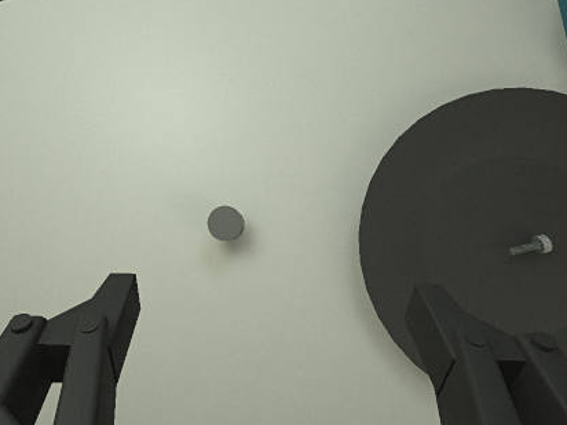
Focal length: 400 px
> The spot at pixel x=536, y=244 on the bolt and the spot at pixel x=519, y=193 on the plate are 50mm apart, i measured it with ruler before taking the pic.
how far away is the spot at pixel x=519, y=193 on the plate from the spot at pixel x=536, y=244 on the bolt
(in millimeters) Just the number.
50
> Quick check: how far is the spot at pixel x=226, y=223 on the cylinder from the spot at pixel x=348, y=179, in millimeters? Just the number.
132
